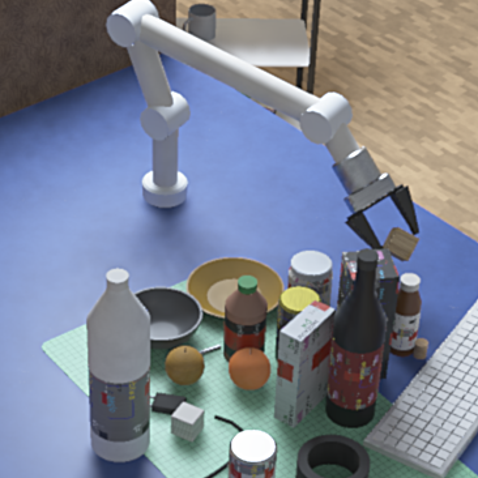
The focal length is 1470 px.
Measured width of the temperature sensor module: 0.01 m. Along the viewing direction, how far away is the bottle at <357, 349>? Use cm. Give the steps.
Actual size: about 7.1 cm
Edges: (333, 335), (383, 341)
Apparent size = sqrt((383 - 333)^2 + (341 - 335)^2) = 50 px
Depth = focal length * actual size / apparent size = 1470 * 7.1 / 50 = 208.7 cm
